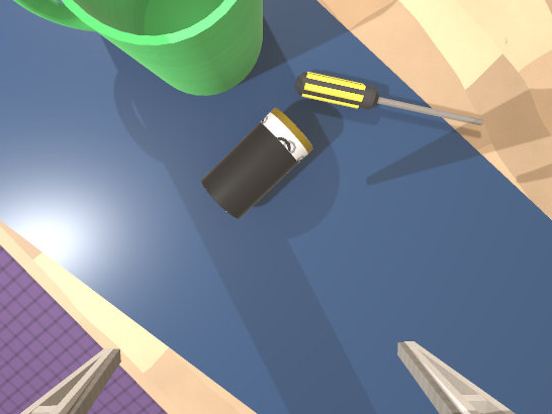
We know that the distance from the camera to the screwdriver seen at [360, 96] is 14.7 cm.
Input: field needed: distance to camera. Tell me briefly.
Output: The camera is separated from the screwdriver seen at [360, 96] by 14.7 cm.
